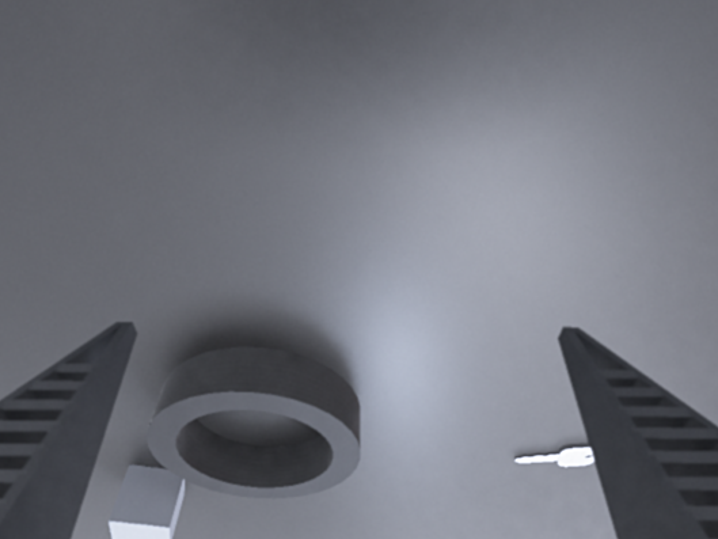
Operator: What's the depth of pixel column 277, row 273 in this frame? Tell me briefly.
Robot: Somewhere near 186 mm.
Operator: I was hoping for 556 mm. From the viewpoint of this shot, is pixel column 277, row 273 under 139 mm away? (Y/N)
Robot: N
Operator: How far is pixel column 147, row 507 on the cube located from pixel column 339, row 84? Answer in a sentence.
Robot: It's about 262 mm.
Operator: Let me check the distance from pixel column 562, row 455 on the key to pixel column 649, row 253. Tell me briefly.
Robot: roughly 146 mm
